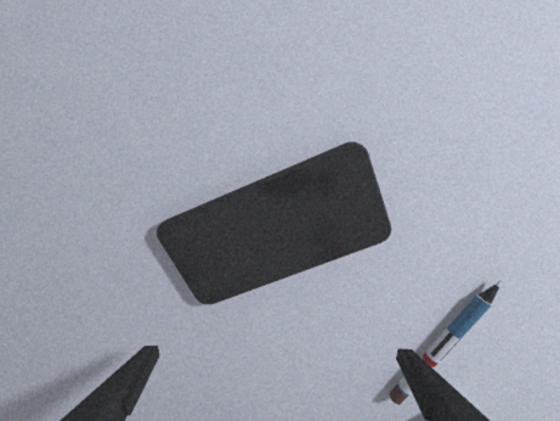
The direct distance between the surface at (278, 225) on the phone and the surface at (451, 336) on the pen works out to 15.6 cm.
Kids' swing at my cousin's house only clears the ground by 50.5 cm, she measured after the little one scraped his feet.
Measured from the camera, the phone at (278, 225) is 18.2 cm away.
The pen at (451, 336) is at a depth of 21.1 cm.
